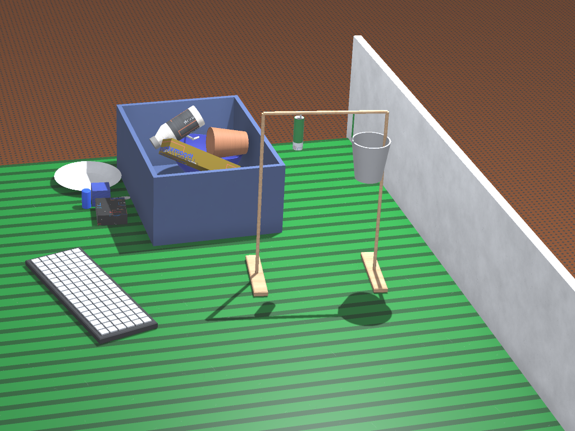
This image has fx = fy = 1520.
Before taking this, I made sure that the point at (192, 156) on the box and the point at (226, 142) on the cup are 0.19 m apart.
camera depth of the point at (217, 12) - 7.96 m
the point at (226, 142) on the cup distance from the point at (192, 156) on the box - 0.19 m
